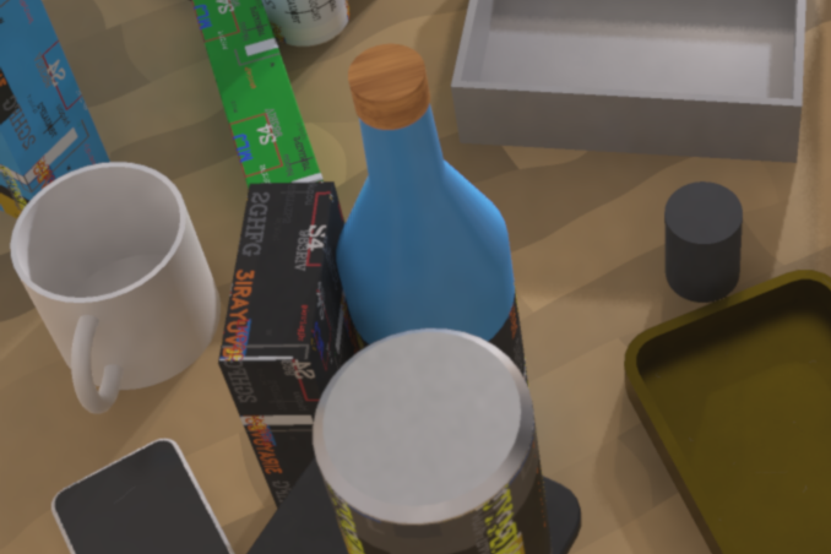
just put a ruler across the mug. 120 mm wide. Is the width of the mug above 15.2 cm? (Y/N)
N.
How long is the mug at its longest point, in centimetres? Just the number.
16.9
